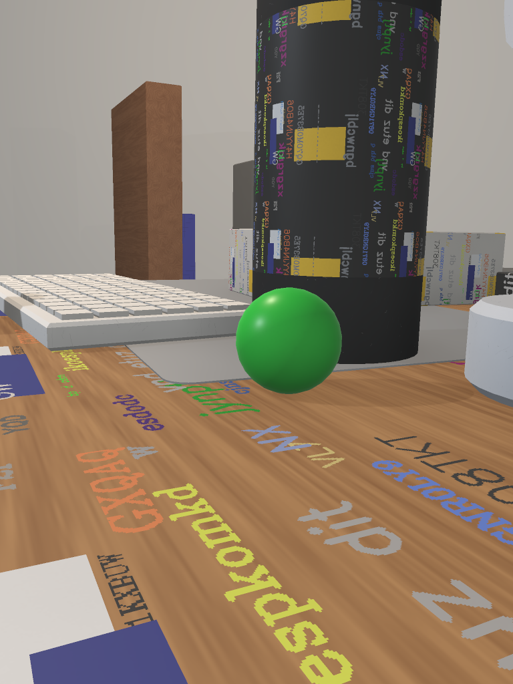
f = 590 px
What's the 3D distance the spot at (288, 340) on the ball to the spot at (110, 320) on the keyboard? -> 13.3 cm
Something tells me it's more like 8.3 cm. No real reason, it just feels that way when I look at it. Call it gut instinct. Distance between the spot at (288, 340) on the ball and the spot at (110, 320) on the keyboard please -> 13.3 cm
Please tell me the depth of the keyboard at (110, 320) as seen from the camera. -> 30.3 cm
